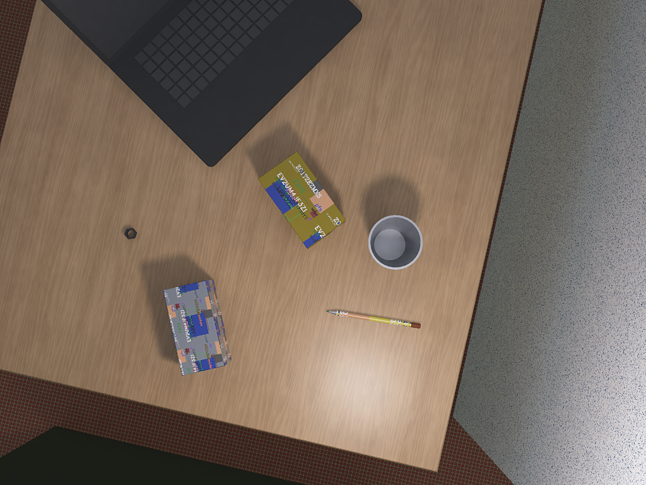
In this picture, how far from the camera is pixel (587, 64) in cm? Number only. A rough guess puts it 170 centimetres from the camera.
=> 134.7
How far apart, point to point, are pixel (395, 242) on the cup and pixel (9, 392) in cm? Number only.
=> 114.4
